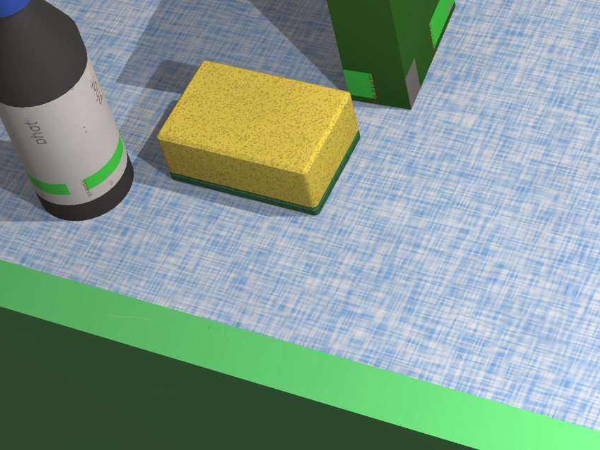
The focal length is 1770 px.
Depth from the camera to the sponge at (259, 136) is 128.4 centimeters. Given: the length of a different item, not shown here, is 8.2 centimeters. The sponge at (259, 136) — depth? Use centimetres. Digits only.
128.4
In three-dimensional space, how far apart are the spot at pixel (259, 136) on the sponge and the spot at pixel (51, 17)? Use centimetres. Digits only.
17.5
